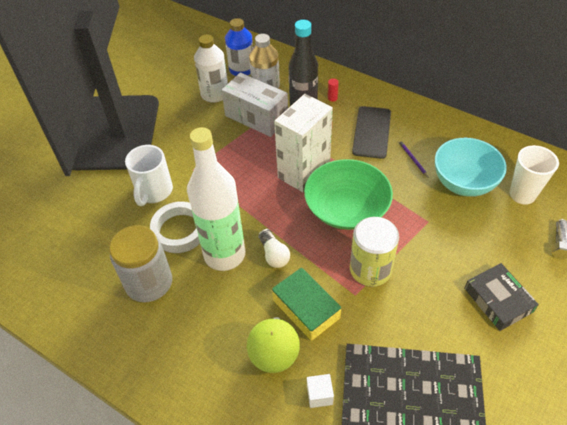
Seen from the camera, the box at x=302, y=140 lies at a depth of 104 centimetres.
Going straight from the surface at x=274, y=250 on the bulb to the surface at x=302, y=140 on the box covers 20 centimetres.
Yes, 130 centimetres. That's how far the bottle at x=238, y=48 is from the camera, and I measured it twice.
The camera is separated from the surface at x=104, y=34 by 119.6 centimetres.
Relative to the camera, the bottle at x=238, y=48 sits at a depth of 130 centimetres.
